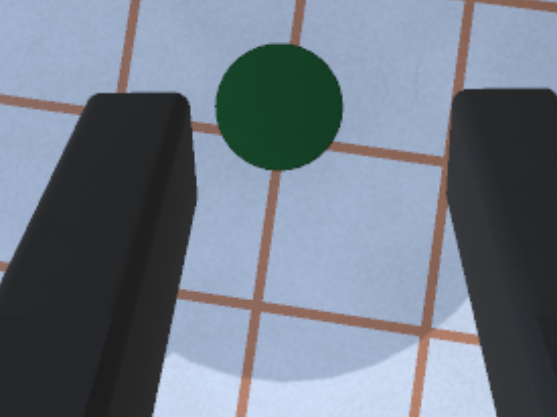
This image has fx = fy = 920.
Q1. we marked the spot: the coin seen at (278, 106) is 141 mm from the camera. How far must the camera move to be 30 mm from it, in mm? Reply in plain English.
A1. That would be 111 mm.

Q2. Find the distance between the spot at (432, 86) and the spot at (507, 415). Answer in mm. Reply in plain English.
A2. It comes to 68 mm.

